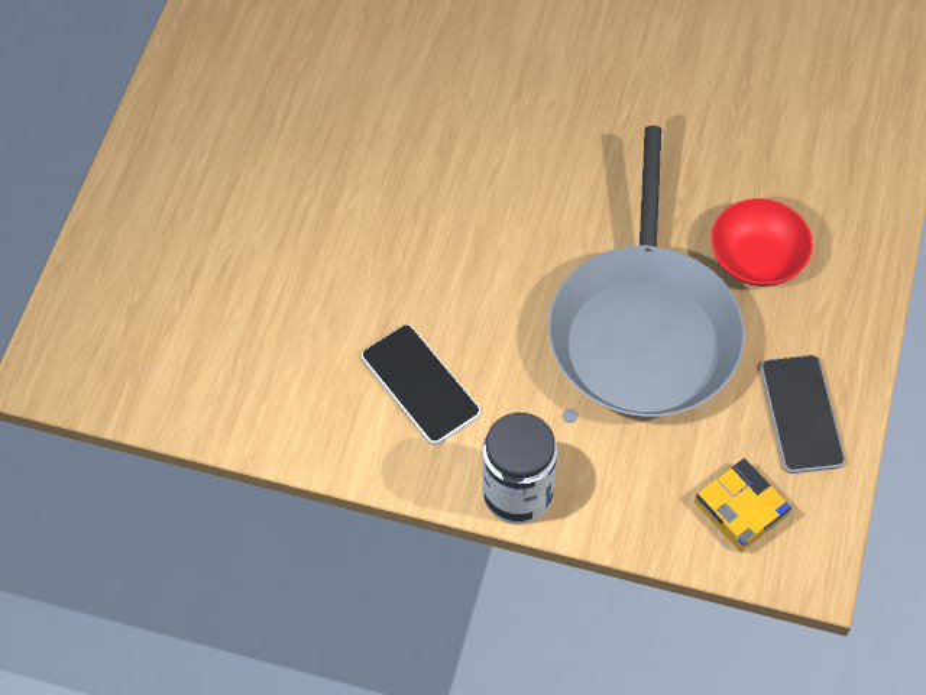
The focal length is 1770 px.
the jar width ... 0.08 metres
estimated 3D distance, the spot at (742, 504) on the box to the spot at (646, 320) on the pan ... 0.28 metres
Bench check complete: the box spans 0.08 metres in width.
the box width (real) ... 0.08 metres
